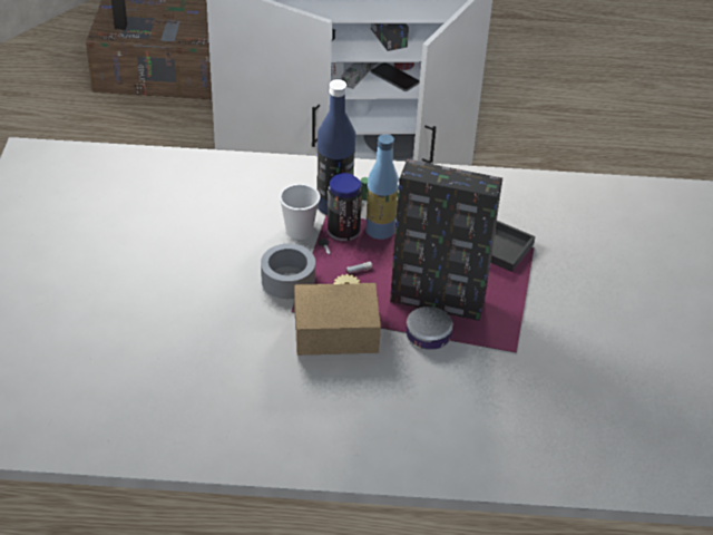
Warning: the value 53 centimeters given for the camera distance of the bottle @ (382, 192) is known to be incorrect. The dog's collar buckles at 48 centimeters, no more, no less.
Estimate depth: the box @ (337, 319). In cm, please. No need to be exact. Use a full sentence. The box @ (337, 319) has a depth from the camera of 226 centimeters.
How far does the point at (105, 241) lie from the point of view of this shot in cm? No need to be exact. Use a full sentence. Measured from the camera, the point at (105, 241) is 249 centimeters away.
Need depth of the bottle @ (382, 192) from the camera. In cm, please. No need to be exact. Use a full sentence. The depth at the bottle @ (382, 192) is 244 centimeters.
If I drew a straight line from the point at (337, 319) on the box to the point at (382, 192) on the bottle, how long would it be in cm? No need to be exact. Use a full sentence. A straight line from the point at (337, 319) on the box to the point at (382, 192) on the bottle would be 31 centimeters long.
